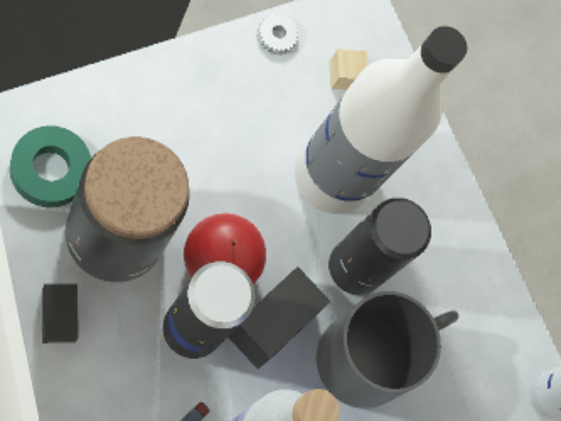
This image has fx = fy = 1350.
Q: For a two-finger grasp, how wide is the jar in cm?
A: about 8.4 cm
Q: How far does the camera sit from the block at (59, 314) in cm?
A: about 112.4 cm
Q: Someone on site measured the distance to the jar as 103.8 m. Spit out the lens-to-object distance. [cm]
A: I think there's been a mix-up: it looks like 103.8 cm, not 103.8 m.
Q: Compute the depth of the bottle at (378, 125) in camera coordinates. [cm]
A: about 105.7 cm
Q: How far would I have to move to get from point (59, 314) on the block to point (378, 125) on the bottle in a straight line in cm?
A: about 31 cm
